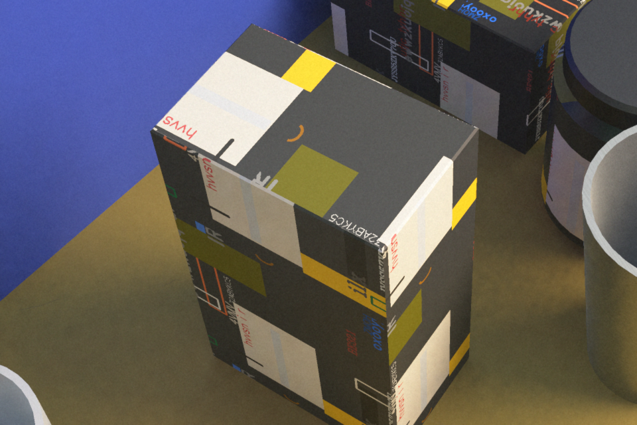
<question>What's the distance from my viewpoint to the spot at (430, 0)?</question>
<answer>About 0.58 meters.</answer>
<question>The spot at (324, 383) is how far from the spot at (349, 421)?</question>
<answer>Around 0.024 meters, point to point.</answer>
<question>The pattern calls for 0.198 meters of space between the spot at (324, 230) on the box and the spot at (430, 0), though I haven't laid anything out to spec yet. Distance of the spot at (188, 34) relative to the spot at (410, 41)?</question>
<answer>Straight line: 0.106 meters.</answer>
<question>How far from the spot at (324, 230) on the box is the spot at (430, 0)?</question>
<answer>Around 0.202 meters.</answer>
